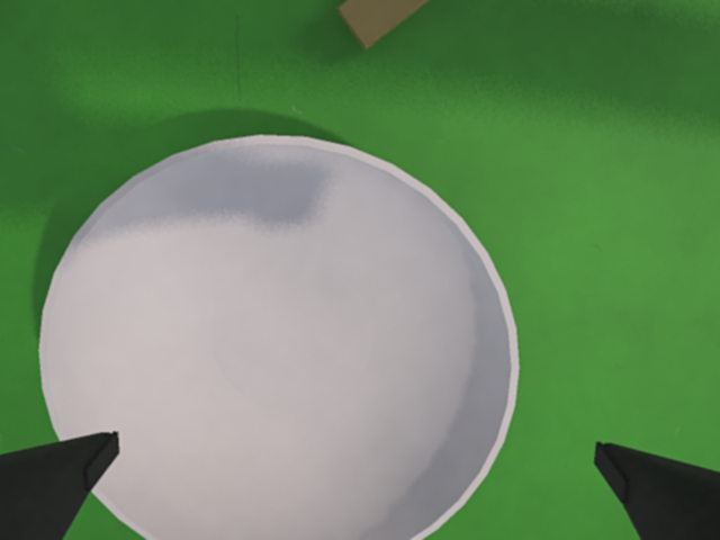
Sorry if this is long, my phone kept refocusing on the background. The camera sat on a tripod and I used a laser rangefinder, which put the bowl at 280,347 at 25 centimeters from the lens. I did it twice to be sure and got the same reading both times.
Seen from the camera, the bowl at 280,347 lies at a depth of 25 centimeters.
